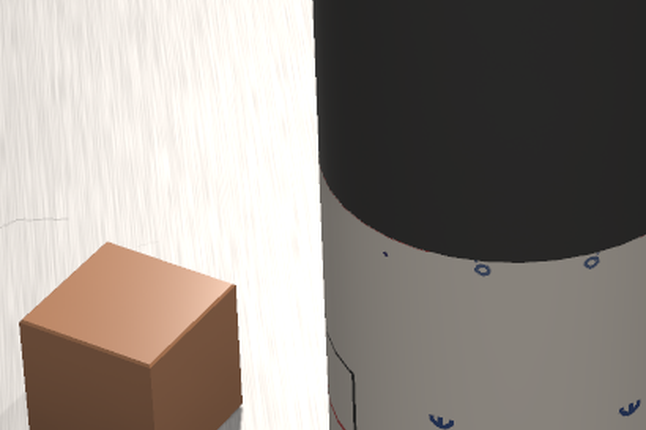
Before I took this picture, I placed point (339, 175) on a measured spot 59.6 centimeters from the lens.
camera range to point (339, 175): 59.6 centimeters.
